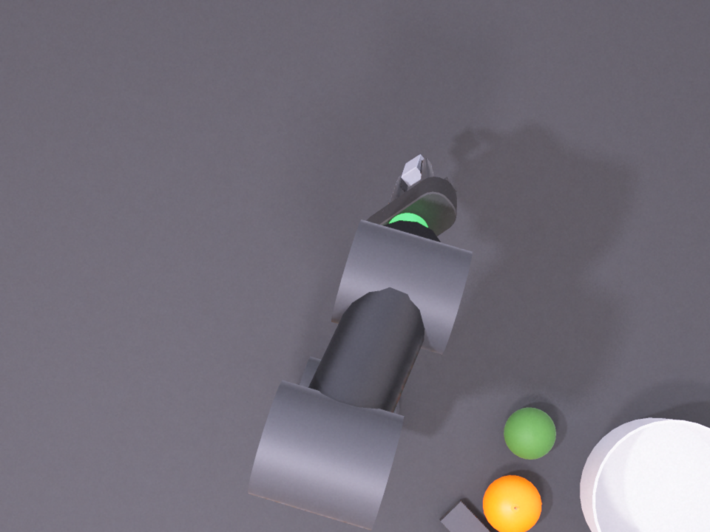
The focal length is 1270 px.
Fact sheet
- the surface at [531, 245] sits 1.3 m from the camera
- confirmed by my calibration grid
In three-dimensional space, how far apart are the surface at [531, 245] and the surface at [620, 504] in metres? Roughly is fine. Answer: 0.3
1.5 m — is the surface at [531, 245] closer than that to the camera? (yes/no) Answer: Yes.
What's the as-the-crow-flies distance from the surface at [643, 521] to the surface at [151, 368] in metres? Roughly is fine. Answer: 0.5
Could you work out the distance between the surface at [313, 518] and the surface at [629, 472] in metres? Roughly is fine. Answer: 0.3
